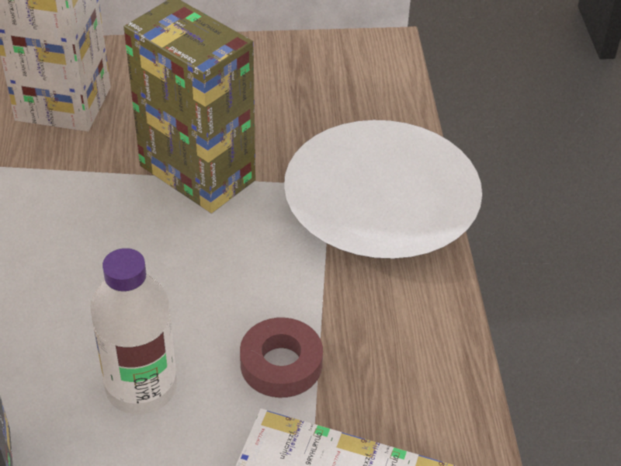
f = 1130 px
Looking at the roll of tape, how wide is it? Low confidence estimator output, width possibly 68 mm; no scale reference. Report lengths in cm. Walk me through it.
Depth: about 90.0 cm
Endpoints: (240, 357), (322, 357)
Span in the image = 322 - 240 = 82 px
Actual span = depth * span in the image / focal length = 90.0 * 82 / 1130 = 6.5 cm
